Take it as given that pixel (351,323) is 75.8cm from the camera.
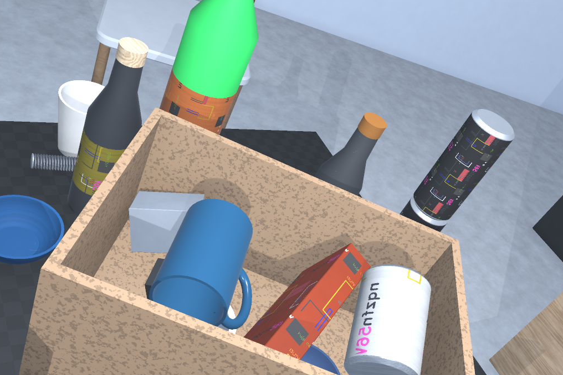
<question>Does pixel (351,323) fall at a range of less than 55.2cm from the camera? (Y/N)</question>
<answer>N</answer>
